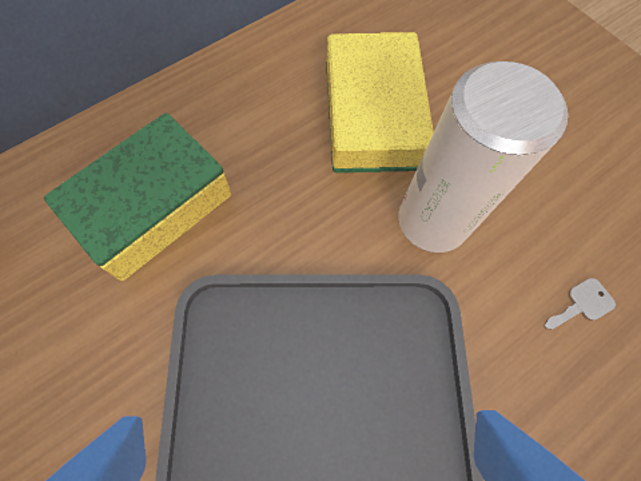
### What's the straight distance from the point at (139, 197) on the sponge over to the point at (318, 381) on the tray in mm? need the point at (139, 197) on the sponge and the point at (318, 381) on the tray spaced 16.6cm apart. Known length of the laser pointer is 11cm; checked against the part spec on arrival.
168

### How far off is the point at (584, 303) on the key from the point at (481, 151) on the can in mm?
170

